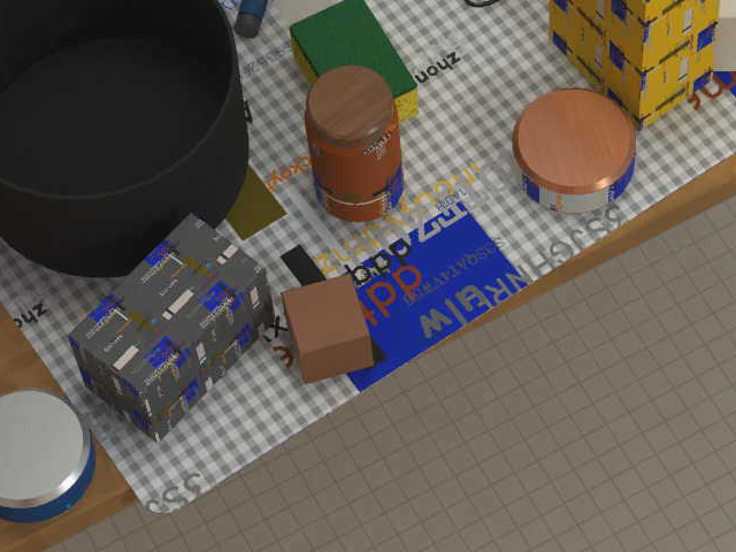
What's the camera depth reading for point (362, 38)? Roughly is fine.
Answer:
6 feet
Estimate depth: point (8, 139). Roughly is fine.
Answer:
6 feet
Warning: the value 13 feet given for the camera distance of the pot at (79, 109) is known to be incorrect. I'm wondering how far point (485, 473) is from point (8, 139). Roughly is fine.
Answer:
2 feet
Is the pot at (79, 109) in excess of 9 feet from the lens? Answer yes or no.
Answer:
No
